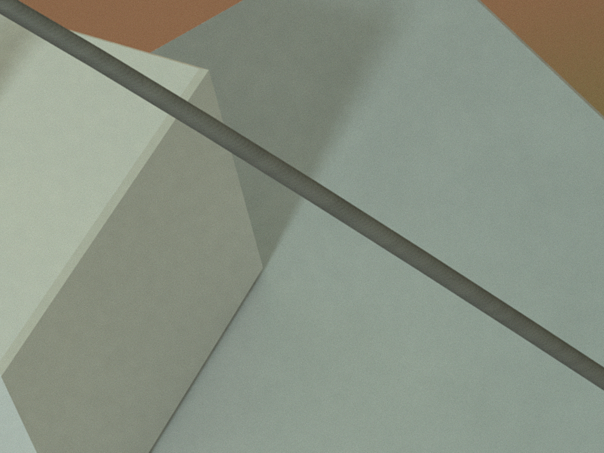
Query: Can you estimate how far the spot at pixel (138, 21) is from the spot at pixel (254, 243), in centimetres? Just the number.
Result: 116.8
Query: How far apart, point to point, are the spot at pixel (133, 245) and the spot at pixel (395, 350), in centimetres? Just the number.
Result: 11.3
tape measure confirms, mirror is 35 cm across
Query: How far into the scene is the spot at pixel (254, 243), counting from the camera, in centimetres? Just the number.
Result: 72.8
